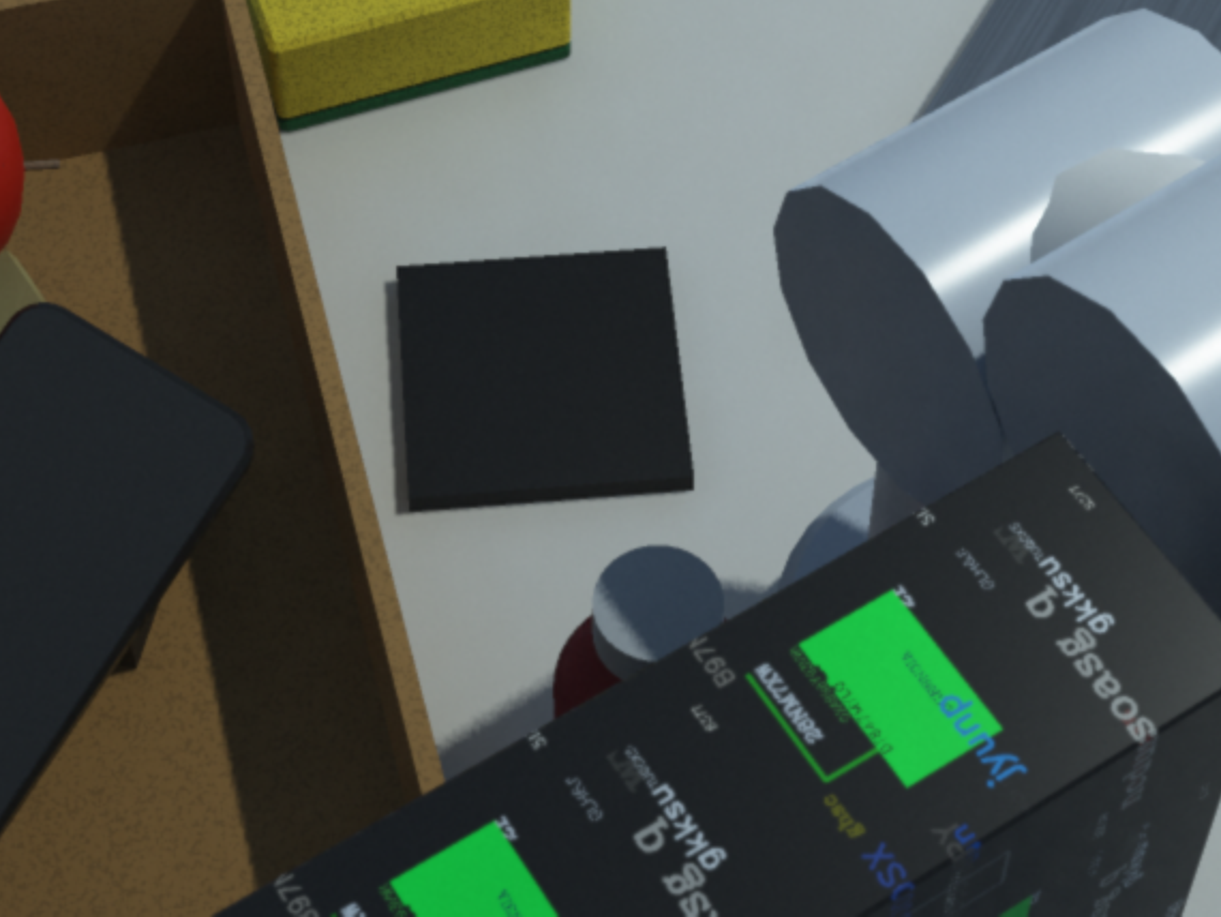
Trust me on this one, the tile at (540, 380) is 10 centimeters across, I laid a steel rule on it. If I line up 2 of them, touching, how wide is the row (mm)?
200 mm
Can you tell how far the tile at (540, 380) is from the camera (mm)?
1108 mm
